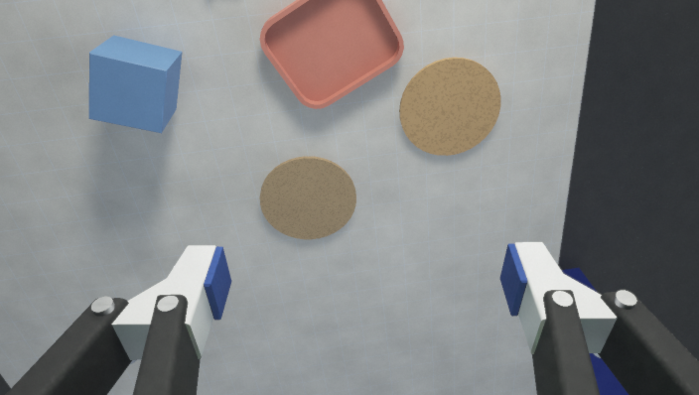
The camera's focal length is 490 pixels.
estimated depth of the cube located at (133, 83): 34.2 cm
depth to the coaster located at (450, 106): 41.6 cm
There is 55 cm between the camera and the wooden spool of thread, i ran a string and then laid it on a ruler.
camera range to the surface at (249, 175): 44.1 cm
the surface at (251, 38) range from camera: 37.8 cm
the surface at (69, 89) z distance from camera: 39 cm
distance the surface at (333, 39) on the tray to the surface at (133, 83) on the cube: 14.9 cm
